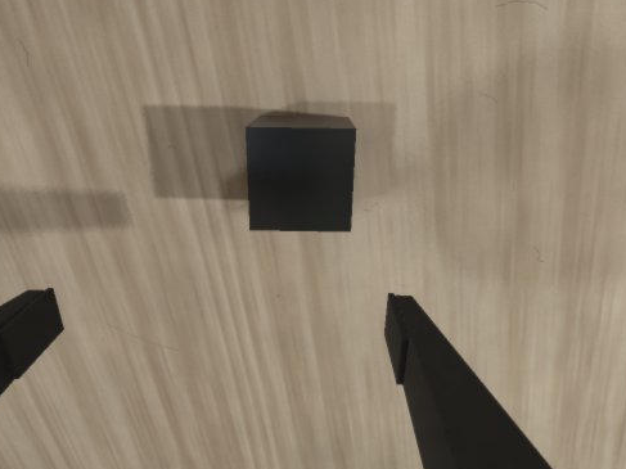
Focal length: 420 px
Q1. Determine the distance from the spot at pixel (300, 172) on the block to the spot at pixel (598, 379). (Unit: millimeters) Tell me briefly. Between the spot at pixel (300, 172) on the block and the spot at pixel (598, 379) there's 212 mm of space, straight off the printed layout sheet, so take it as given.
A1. It's 212 mm, as stated.

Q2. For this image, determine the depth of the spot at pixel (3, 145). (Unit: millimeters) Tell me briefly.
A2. Depth: 189 mm.

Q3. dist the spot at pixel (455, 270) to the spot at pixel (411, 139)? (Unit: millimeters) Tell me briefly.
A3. I get 71 mm.

